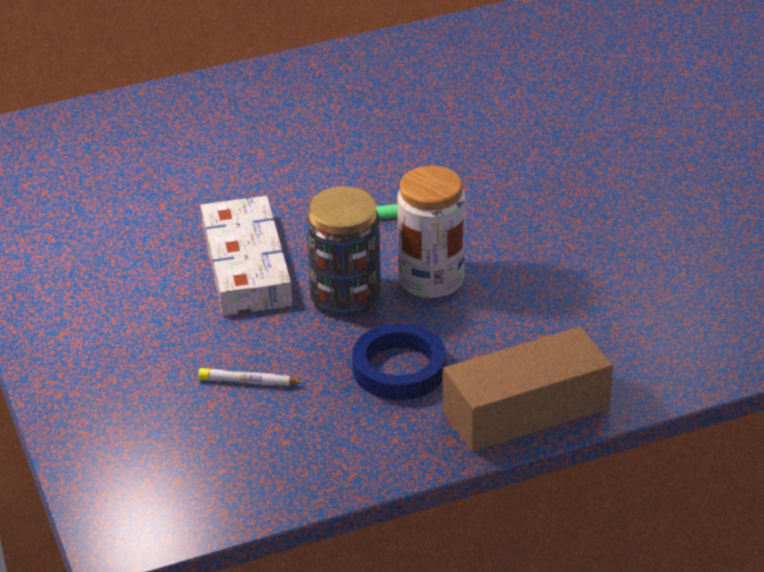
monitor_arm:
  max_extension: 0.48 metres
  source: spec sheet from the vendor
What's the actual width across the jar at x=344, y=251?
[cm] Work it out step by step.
Distance from the camera ≈ 220.1 cm
Edges: (308, 252), (379, 250)
Apparent size = sqrt((379 - 308)^2 + (252 - 250)^2) = 71 px
Focal length ≈ 1880 px
Real size = distance from the camera * apparent size / focal length = 220.1 * 71 / 1880 = 8.3 cm
